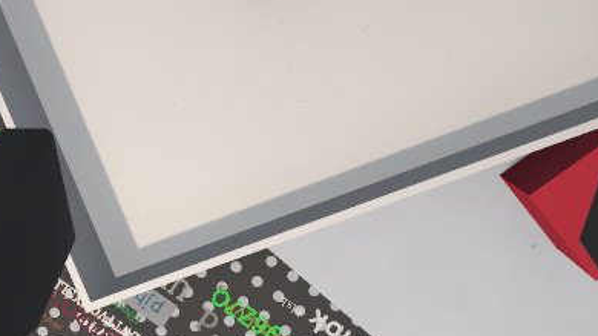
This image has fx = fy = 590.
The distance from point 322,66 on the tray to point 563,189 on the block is 126 millimeters.
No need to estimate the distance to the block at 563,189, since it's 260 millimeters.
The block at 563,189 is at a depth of 260 millimeters.
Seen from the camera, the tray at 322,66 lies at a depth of 300 millimeters.
